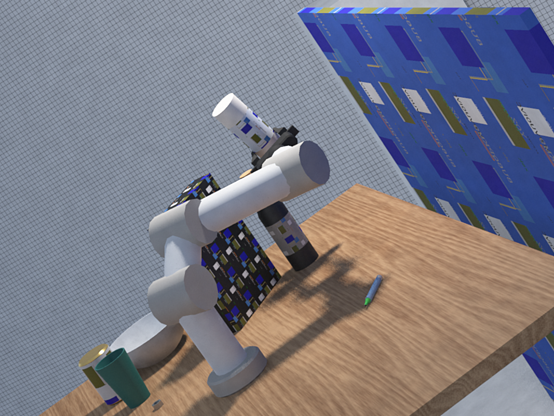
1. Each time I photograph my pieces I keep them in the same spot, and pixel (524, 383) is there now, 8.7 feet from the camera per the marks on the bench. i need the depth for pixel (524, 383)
8.7 feet
